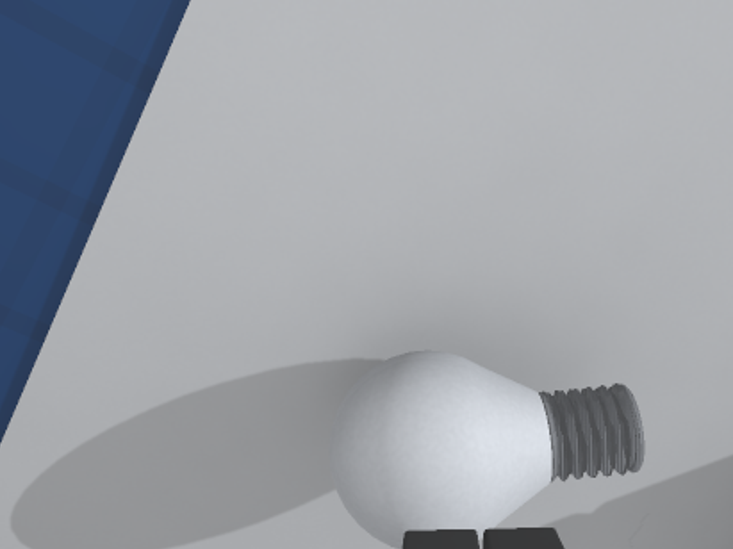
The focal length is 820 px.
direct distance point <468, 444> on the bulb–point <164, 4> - 0.072 metres
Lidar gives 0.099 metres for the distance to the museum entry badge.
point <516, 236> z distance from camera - 0.126 metres
